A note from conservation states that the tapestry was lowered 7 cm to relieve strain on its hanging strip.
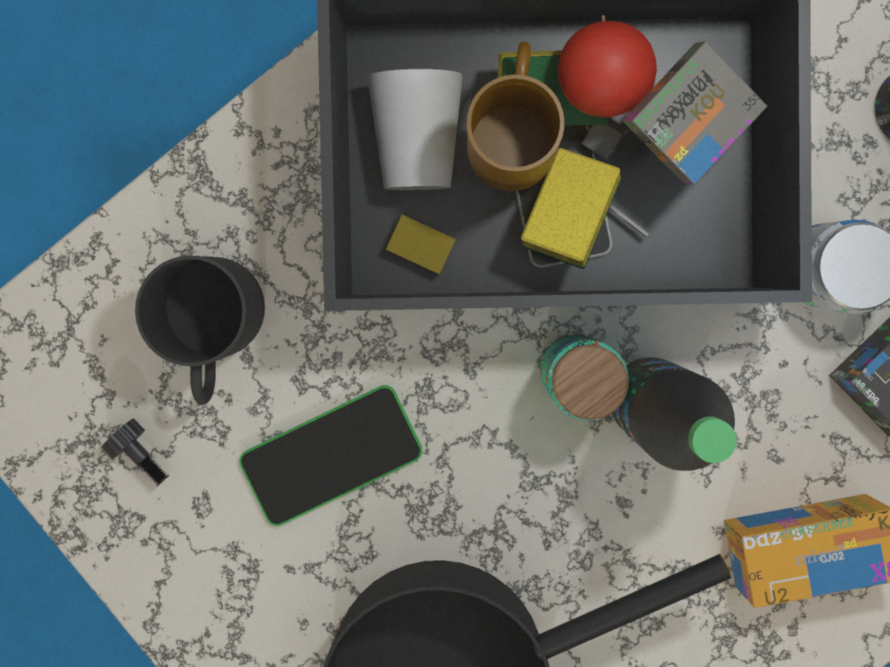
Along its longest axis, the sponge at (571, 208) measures 9 cm.
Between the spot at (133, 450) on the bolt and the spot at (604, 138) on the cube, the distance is 50 cm.
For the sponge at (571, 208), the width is 6 cm.
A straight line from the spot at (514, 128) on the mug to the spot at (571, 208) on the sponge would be 8 cm long.
